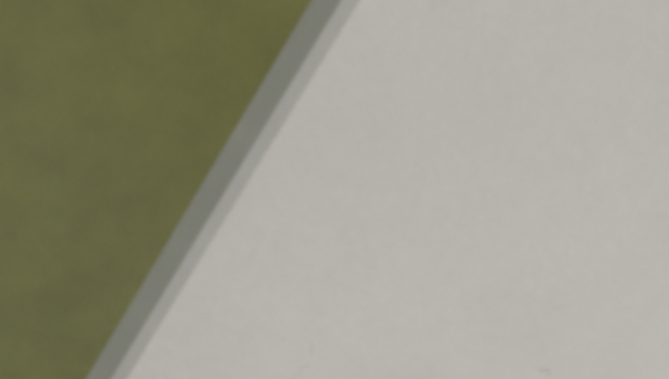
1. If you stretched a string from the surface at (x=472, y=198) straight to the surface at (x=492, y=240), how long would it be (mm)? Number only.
9
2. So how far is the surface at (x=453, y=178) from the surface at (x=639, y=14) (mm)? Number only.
37
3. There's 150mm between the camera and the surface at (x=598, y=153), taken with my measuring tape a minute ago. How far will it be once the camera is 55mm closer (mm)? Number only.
95
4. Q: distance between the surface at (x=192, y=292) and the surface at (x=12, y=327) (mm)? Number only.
969
